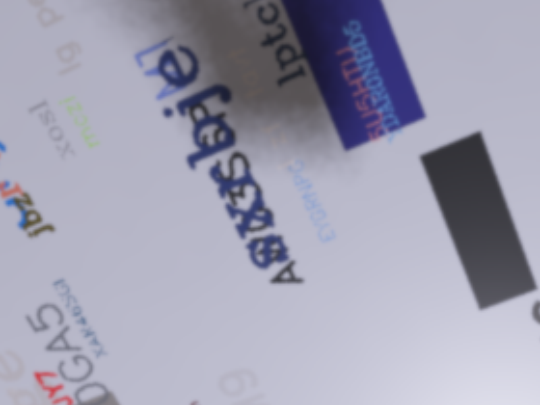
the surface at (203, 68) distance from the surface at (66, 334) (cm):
6.9
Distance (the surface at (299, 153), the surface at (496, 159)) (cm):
4.1
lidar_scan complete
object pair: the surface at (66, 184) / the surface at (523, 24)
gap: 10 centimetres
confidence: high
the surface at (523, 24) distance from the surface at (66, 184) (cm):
10
